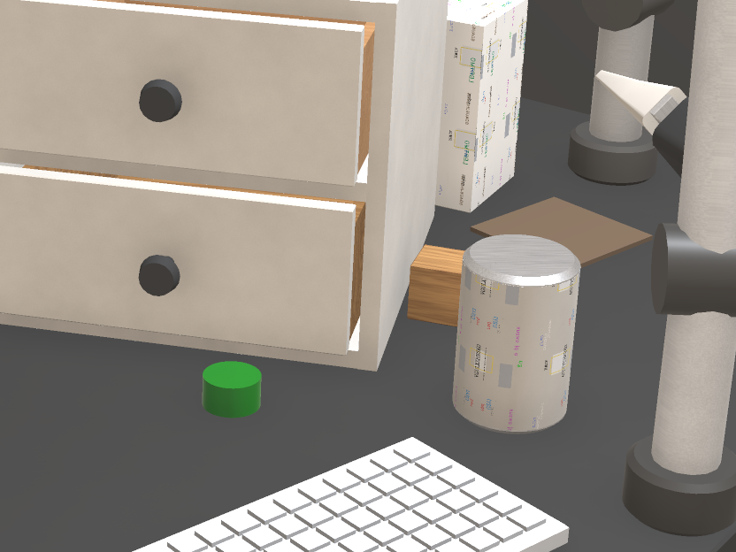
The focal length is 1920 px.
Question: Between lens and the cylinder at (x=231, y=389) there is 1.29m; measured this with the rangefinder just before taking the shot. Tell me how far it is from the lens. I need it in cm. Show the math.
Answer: Depth ≈ 129.0 cm (your figure)
So the depth is 129.0 cm.
